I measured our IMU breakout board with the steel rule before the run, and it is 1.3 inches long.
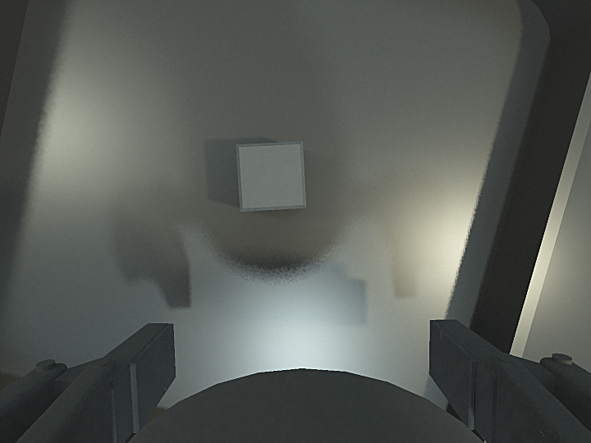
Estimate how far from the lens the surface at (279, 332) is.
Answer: The surface at (279, 332) sits about 7.1 inches away.
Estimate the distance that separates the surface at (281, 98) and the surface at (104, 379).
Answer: Around 5.2 inches, point to point.
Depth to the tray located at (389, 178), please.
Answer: Looks like 7 inches.
